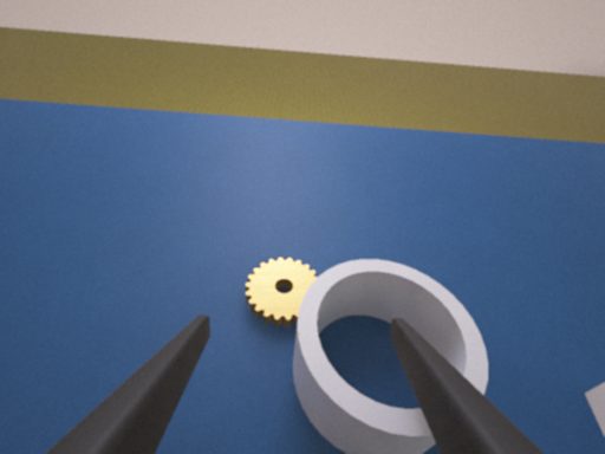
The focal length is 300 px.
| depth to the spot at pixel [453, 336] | 16.7 cm. |
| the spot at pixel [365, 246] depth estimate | 27.1 cm. |
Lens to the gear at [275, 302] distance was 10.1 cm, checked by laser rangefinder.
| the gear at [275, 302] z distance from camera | 10.1 cm. |
